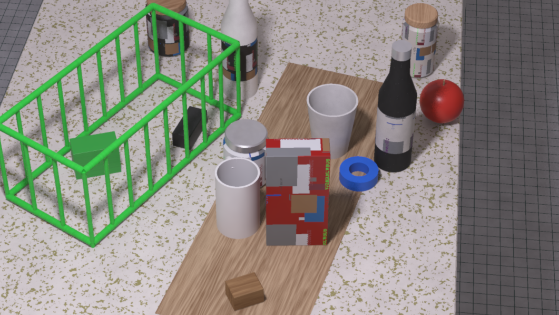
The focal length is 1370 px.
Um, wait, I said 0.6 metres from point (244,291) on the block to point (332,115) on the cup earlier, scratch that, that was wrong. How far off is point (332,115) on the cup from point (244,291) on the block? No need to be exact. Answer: 0.3 metres
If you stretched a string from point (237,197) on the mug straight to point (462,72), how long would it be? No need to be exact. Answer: 1.8 metres
